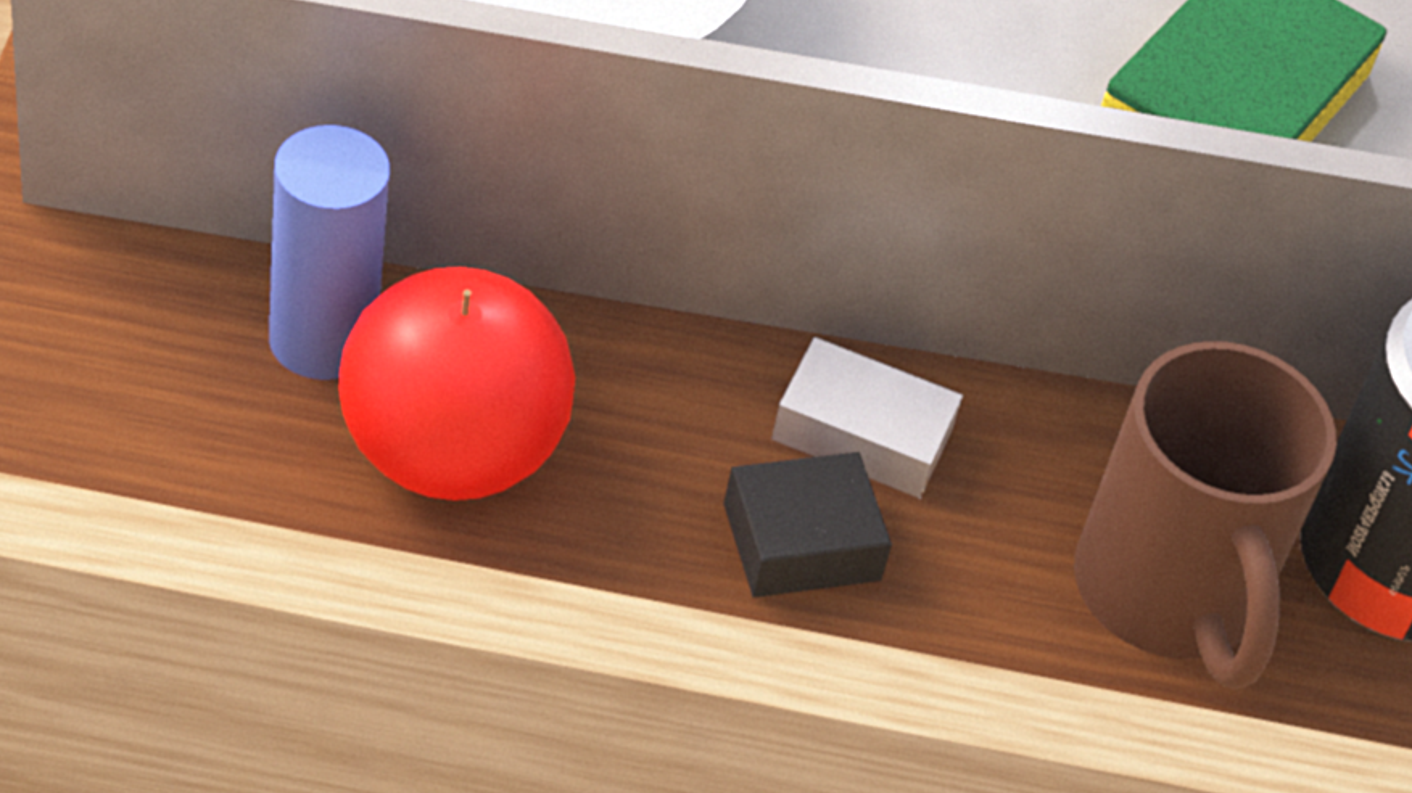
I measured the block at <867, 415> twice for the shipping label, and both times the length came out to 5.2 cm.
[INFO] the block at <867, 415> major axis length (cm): 5.2
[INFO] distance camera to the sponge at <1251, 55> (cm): 108.1
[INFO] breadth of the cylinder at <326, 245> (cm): 3.2
